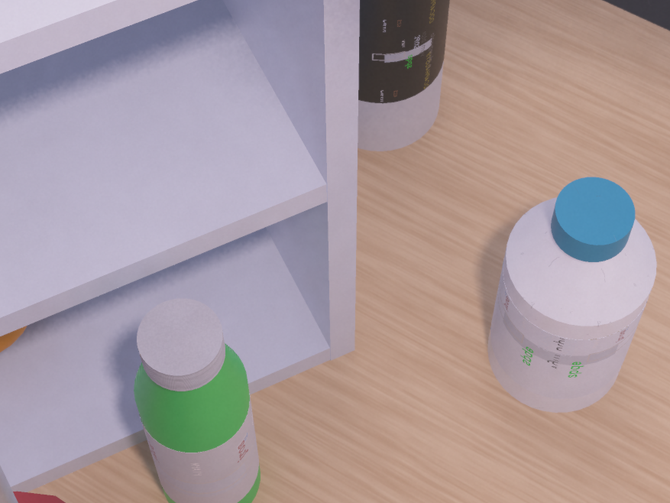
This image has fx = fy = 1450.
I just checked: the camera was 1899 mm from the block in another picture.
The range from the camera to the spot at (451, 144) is 705 mm.
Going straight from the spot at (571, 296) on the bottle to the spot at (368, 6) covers 152 mm.
